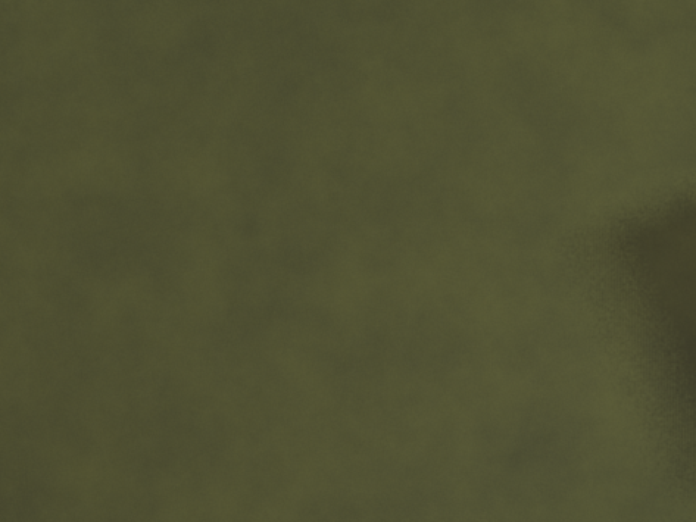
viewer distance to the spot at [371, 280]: 258 cm
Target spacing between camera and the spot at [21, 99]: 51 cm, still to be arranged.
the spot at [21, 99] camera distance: 260 cm
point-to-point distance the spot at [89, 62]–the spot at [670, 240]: 38 cm
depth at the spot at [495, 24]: 260 cm
